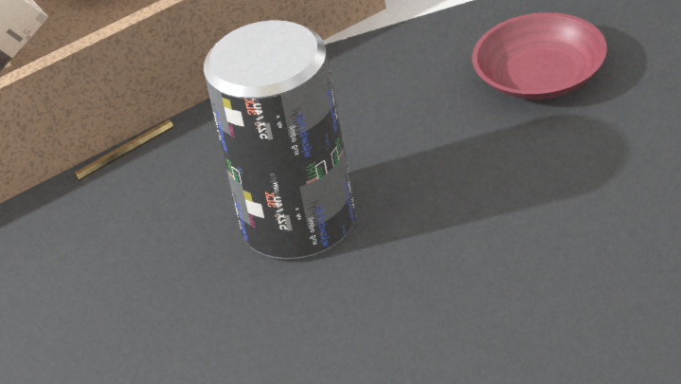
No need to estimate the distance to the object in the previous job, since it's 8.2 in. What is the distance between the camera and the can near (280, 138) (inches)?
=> Close to 43.9 in.
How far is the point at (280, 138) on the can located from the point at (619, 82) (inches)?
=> Roughly 9.6 in.
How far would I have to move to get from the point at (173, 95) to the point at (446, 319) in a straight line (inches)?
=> Somewhere around 10.2 in.
